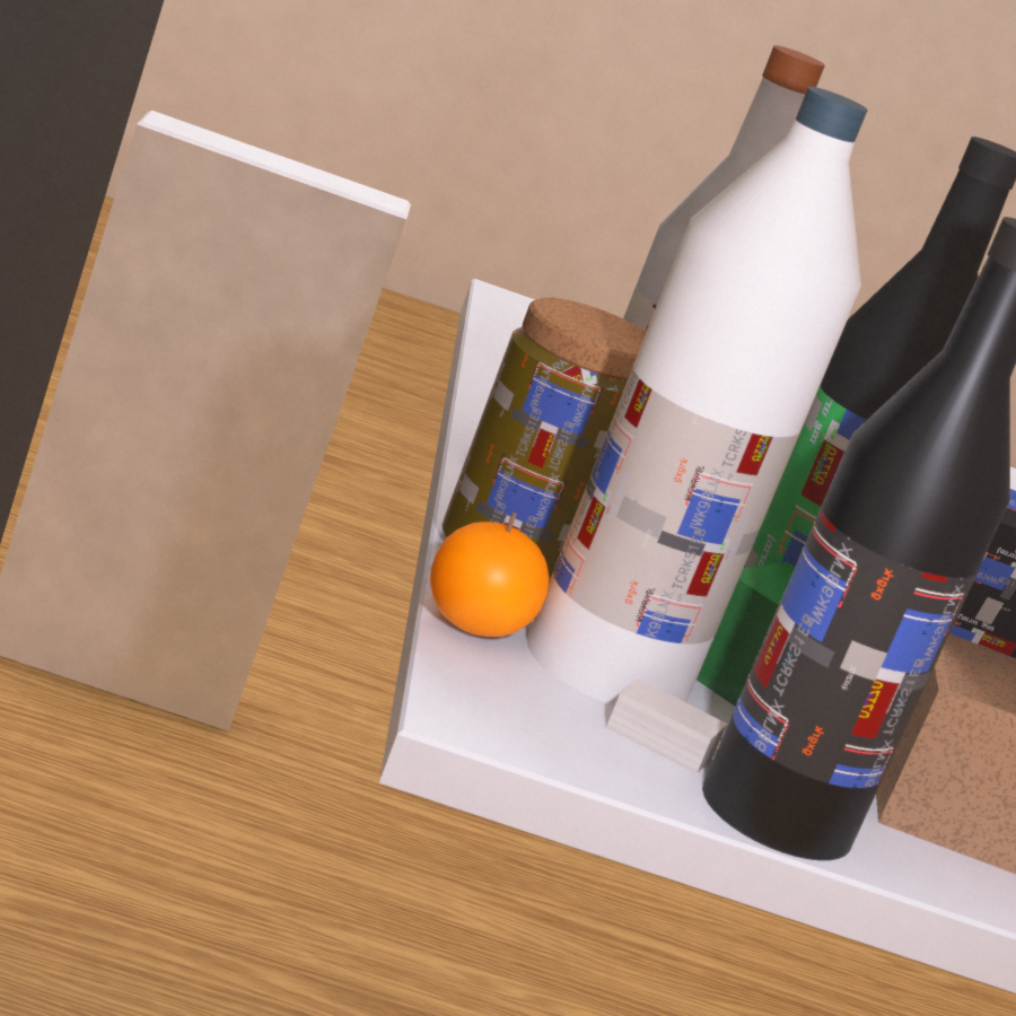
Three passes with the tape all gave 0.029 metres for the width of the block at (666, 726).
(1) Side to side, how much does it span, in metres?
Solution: 0.029 metres, as you mentioned.
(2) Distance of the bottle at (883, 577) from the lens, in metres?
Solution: It's 1.044 metres away.
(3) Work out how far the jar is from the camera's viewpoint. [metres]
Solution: 1.242 metres.
